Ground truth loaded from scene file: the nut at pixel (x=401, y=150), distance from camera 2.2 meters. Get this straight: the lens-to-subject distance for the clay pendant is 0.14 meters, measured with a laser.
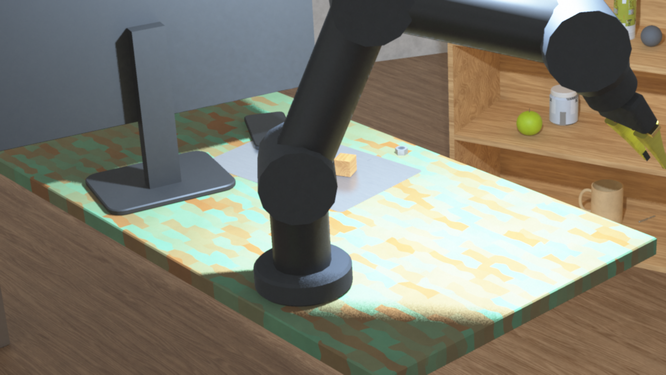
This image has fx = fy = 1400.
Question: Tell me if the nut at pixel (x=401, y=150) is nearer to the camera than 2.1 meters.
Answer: No.

